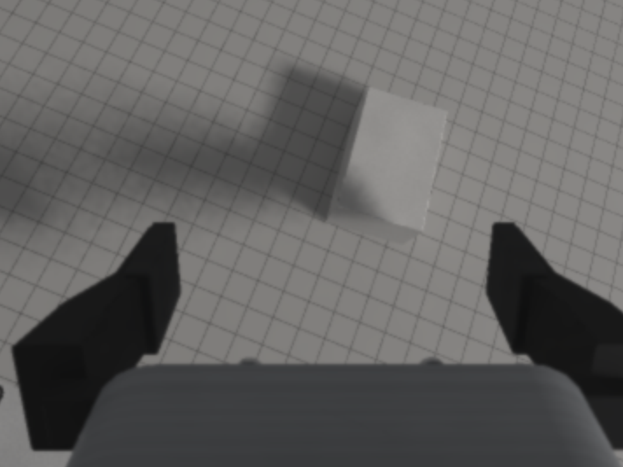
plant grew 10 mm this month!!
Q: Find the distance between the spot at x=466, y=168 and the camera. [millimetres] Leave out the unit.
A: 245
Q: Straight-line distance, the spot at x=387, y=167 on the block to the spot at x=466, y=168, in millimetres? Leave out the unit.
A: 47
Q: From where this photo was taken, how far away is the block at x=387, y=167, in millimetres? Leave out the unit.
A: 214
